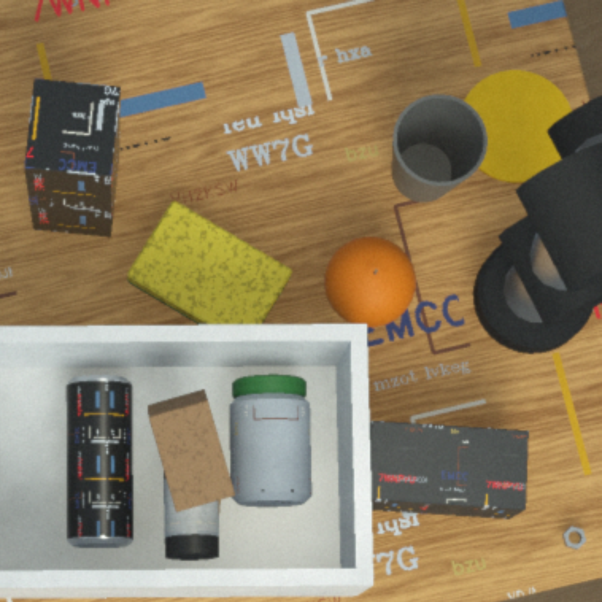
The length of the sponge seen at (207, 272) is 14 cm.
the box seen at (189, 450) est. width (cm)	6
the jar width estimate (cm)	8
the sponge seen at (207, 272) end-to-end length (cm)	14
